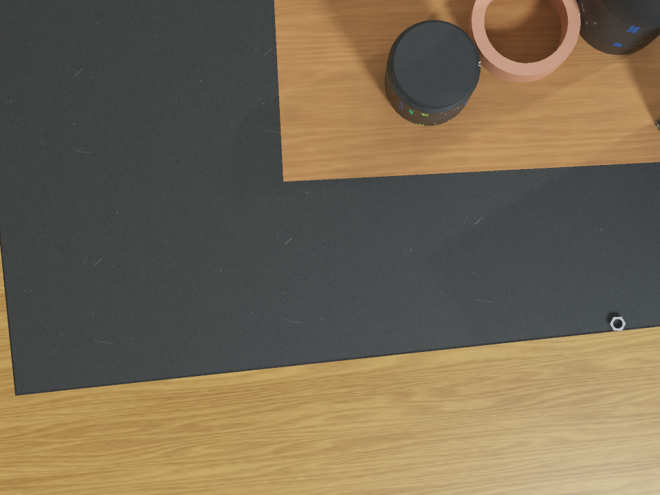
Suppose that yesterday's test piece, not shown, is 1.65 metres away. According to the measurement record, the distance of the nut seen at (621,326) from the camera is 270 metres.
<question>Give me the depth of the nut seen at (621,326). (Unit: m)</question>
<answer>Roughly 1.58 metres. The 270 metres figure must have the wrong number or unit.</answer>
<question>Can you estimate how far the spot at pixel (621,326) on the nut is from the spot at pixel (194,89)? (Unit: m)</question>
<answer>0.45 metres</answer>
